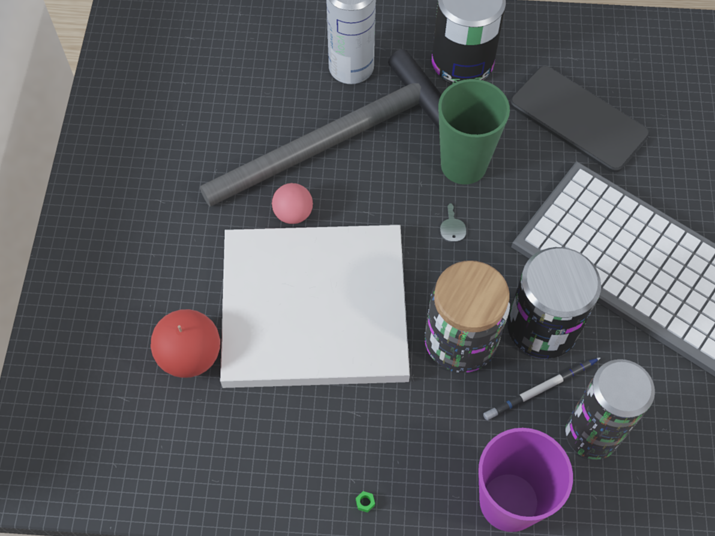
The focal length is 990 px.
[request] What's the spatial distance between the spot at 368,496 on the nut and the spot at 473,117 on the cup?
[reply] approximately 423 mm
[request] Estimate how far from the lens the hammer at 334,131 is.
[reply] approximately 1107 mm
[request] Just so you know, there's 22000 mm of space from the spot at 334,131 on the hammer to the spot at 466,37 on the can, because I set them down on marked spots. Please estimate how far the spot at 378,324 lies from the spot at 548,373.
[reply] approximately 179 mm
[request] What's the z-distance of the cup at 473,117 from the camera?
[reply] approximately 1082 mm
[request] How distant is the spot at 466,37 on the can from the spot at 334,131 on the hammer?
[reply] That 22000 mm doesn't fit this picture. I'd estimate 178 mm.
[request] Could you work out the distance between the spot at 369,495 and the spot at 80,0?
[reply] approximately 1520 mm
